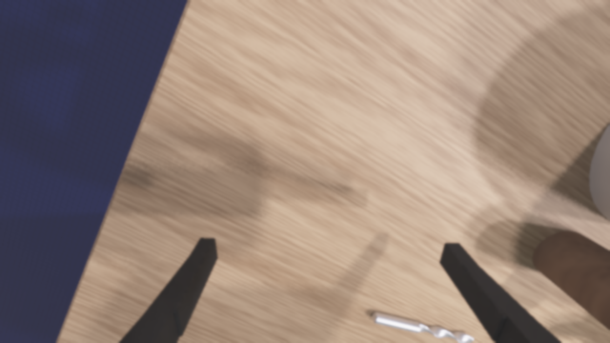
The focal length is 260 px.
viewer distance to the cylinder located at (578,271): 11.1 cm.
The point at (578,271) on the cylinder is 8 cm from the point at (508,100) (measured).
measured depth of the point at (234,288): 14.2 cm.
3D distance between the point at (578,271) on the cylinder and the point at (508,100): 8 cm.
